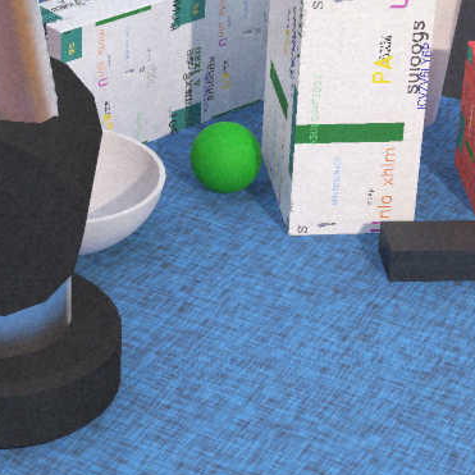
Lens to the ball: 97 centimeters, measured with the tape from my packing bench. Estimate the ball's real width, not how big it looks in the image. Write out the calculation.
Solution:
Depth = 97.0 cm (from the question)
Opposite edges: (190, 157), (260, 157)
Size in the image = 260 − 190 = 70 px
Focal length ≈ 1750 px
True size = depth × size in the image / focal length = 97.0 × 70 / 1750 = 3.9 cm
